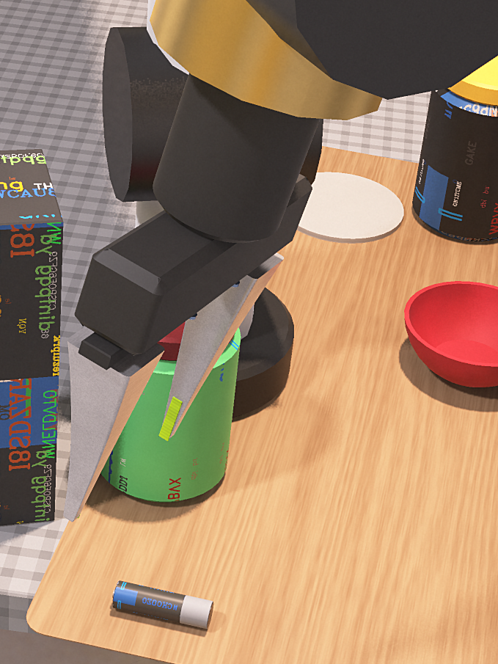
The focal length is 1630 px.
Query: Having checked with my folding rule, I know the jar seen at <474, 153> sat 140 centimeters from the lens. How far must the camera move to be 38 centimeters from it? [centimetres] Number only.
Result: 102
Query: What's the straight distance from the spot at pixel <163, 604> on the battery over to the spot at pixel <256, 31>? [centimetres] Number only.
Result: 49.8
